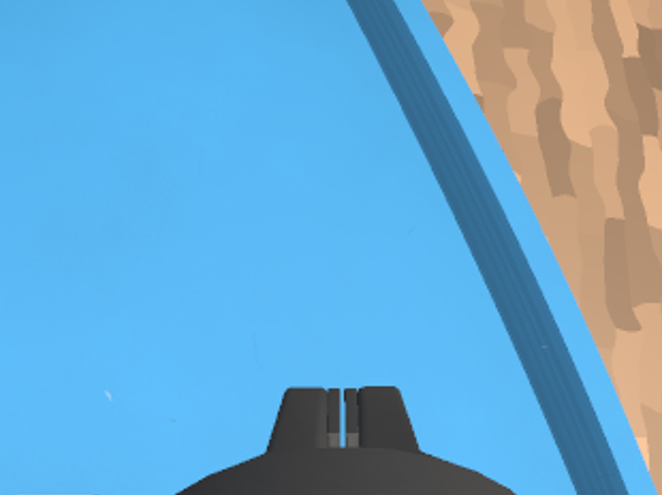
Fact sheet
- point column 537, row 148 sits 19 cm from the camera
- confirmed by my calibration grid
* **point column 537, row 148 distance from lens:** 19 cm
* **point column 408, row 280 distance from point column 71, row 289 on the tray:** 8 cm
